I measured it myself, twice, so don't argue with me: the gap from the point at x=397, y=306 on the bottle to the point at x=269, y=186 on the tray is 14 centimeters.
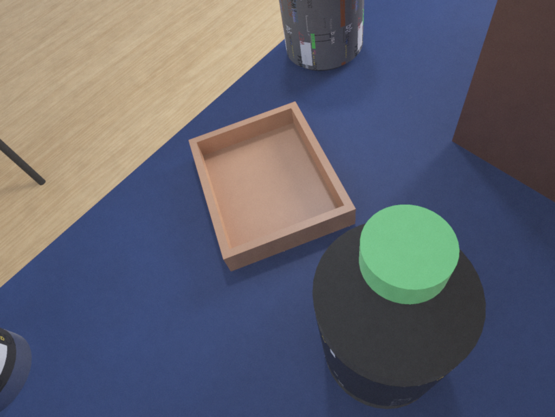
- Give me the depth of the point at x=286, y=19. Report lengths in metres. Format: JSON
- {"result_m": 0.252}
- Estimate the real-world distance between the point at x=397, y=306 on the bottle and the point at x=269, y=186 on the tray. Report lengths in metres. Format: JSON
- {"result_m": 0.14}
